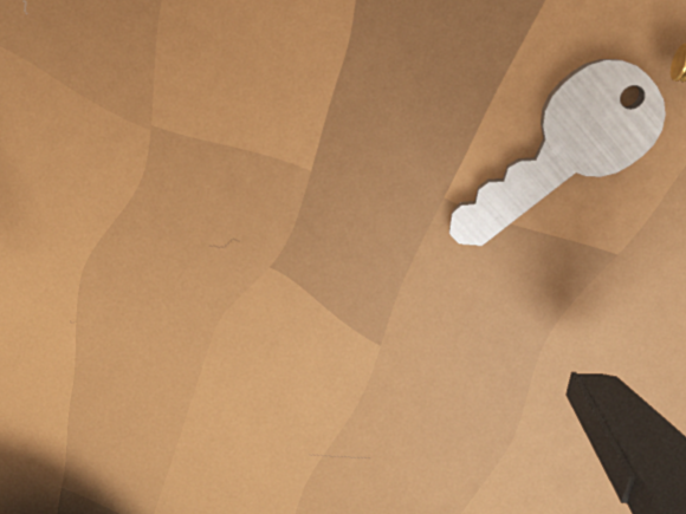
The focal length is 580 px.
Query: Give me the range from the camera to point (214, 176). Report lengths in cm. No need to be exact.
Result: 12 centimetres
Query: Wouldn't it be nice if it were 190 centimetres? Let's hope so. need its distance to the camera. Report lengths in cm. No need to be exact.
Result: 12 centimetres
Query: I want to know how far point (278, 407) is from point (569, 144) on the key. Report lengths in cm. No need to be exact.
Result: 9 centimetres
